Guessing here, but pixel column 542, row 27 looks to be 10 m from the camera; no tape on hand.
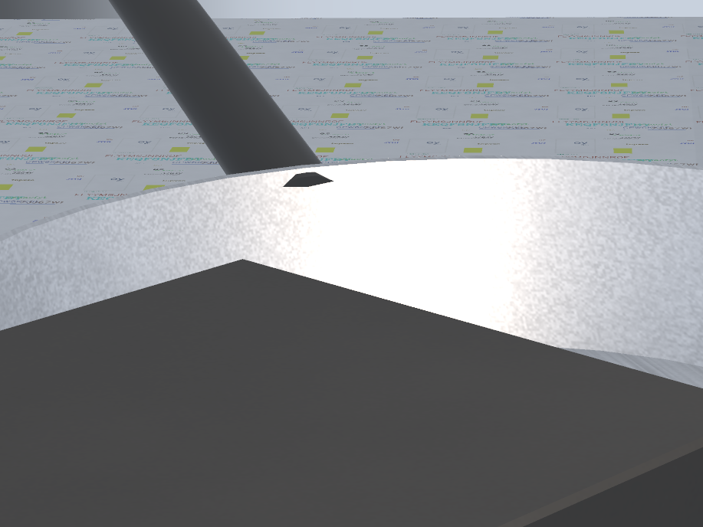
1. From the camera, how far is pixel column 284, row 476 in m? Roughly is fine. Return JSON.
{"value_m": 0.28}
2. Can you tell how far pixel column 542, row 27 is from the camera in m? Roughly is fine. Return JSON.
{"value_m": 4.81}
